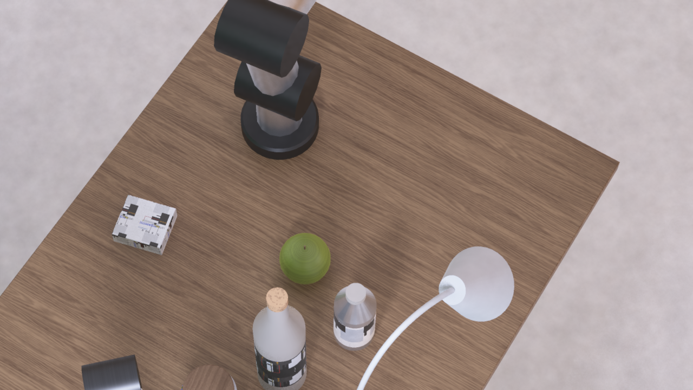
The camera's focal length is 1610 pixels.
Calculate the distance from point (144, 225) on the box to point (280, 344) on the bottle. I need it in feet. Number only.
1.3

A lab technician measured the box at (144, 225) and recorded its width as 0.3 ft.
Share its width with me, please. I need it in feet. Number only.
0.3

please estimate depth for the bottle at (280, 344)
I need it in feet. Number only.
8

